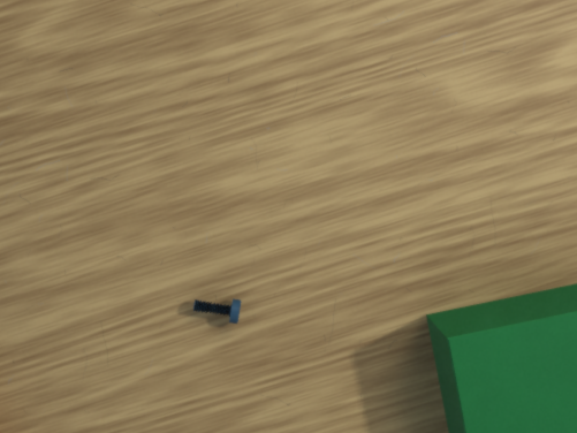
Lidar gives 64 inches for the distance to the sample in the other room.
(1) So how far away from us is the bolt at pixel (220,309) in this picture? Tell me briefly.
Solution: About 15.8 inches from the camera.
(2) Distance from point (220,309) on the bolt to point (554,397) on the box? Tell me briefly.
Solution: About 8 inches.
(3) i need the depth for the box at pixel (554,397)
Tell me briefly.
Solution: The camera is 14.7 inches from the box at pixel (554,397).
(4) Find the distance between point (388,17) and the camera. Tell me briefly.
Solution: Roughly 15.4 inches.
